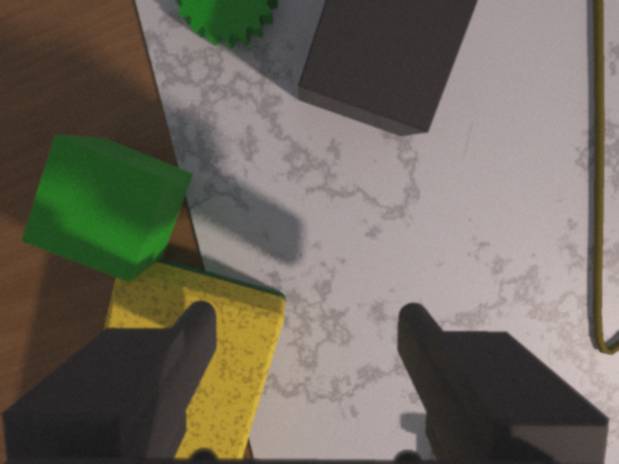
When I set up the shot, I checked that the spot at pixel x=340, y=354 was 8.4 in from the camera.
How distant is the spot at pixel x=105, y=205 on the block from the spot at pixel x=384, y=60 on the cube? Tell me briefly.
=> Straight line: 4.2 in.
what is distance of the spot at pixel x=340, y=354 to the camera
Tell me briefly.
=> That's 8.4 in.
